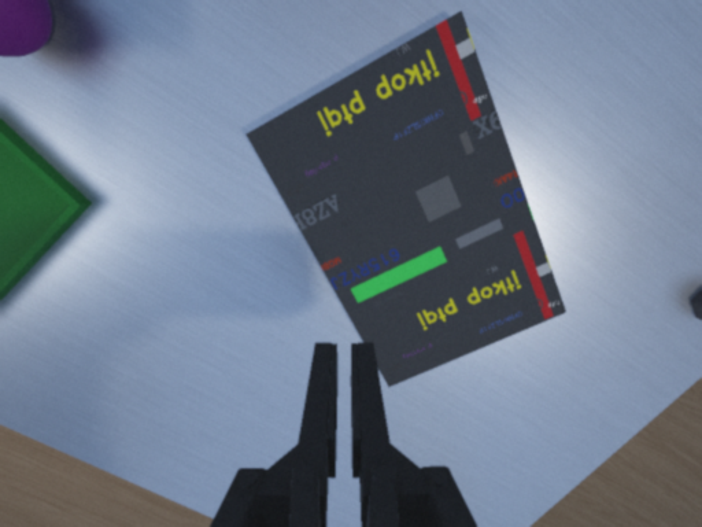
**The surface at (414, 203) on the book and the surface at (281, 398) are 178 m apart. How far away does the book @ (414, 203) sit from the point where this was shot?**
Roughly 202 millimeters.

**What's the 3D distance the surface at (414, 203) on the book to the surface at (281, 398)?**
I think there's been a mix-up: it looks like 178 millimeters, not 178 m.

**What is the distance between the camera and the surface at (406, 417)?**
Roughly 268 millimeters.

